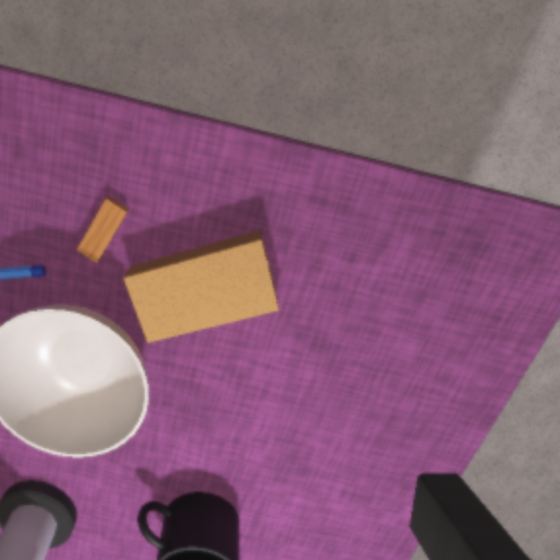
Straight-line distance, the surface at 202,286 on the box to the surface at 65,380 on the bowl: 7 inches.
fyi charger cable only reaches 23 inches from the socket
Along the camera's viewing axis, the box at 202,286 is 17 inches out.
